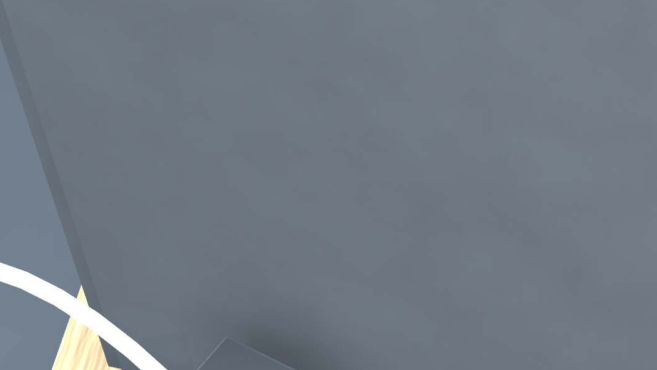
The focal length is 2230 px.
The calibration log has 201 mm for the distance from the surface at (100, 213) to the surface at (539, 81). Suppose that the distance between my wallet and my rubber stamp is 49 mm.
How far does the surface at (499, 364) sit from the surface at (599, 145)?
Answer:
about 131 mm
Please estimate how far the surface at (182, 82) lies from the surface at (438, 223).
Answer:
about 99 mm
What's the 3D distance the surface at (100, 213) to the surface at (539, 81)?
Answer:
201 mm
